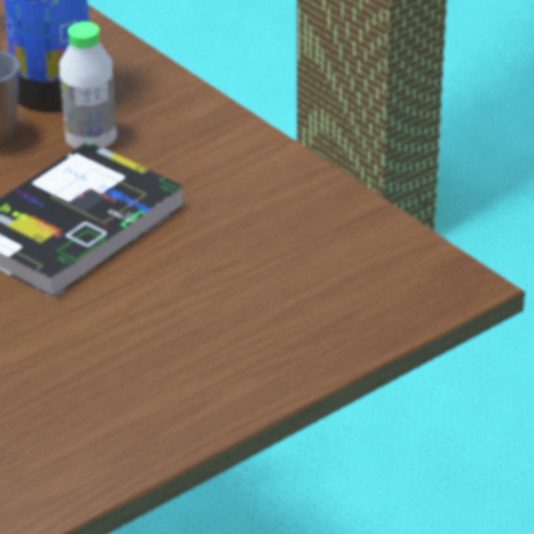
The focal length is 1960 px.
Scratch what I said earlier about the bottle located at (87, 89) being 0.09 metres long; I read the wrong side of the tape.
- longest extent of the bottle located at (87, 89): 0.12 metres
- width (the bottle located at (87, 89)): 0.05 metres
